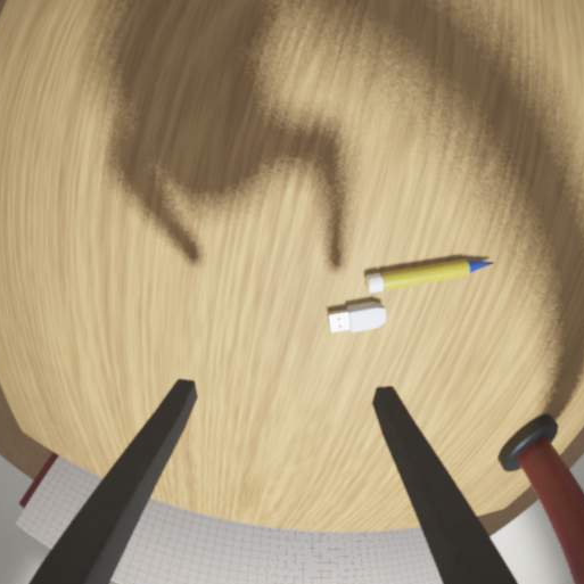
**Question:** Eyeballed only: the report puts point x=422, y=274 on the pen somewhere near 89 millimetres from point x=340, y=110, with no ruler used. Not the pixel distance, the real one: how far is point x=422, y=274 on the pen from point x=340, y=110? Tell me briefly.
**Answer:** 105 millimetres

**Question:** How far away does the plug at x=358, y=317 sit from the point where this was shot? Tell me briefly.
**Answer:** It's roughly 166 millimetres from the lens.

